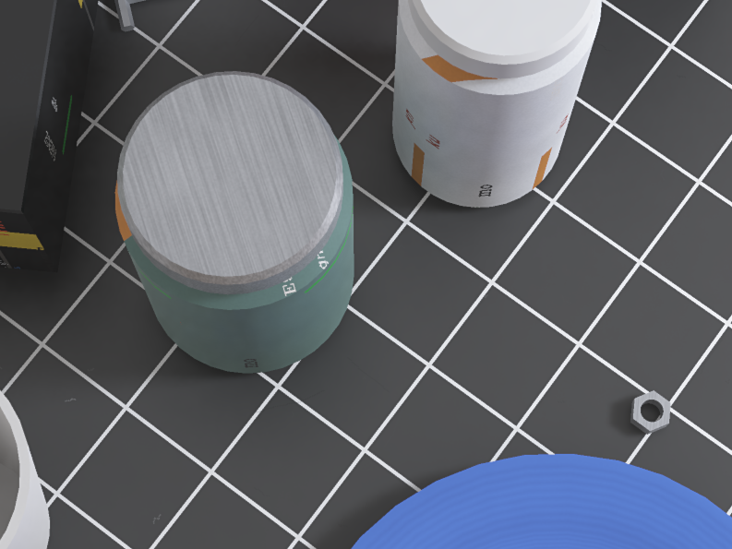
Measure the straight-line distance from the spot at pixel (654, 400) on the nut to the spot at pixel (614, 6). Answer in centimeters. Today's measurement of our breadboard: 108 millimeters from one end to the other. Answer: 15.5 cm
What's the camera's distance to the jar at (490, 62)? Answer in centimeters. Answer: 53.5 cm
